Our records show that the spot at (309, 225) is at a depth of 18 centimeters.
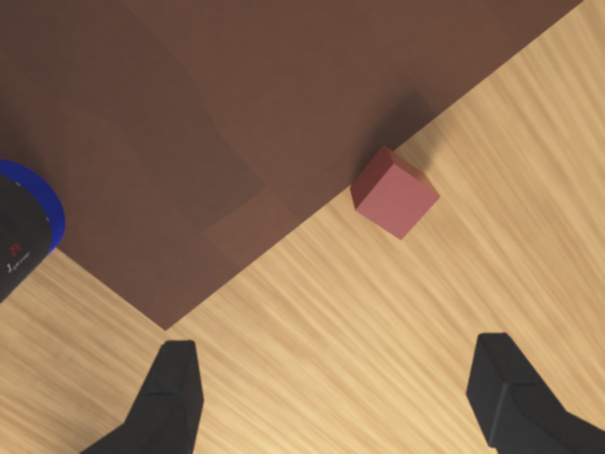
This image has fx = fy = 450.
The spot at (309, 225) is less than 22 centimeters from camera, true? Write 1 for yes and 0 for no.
1

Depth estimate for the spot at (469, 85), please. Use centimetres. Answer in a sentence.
The depth of the spot at (469, 85) is 16 centimeters.

